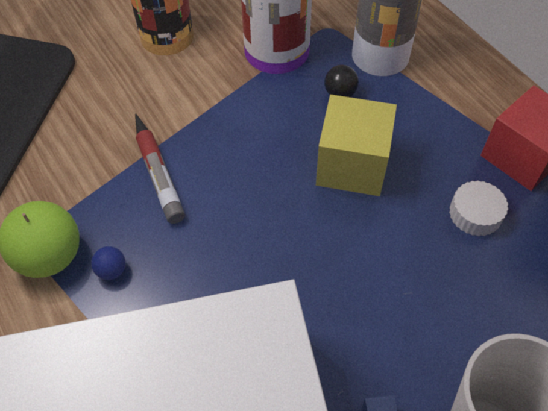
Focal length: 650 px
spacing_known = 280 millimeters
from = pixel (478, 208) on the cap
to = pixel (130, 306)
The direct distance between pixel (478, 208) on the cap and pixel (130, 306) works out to 280 millimeters.
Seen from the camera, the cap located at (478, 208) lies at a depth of 514 millimeters.
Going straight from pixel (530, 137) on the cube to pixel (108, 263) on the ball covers 338 millimeters.
